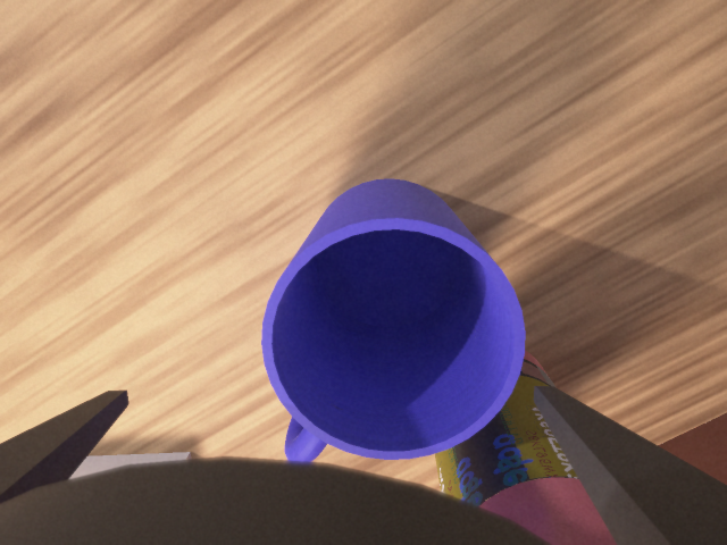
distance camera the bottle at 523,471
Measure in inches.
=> 6.2 inches.
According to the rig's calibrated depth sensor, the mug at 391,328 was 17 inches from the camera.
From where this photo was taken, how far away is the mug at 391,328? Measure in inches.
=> 17 inches.
